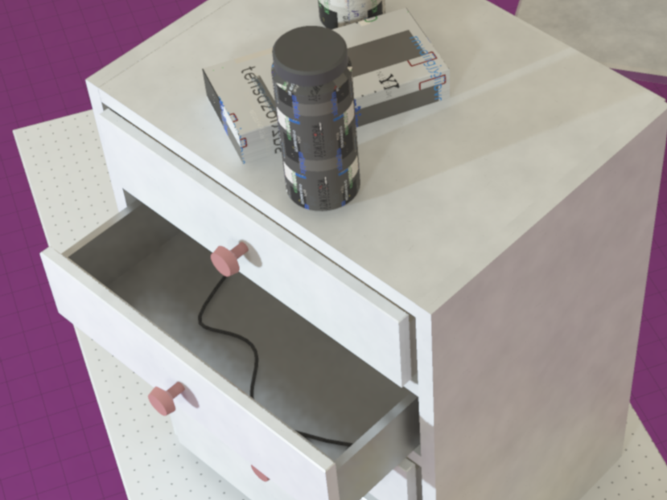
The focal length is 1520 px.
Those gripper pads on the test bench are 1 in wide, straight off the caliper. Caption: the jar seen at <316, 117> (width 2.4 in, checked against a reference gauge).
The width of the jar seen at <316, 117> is 2.4 in.
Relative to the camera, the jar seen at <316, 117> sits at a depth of 46.7 in.
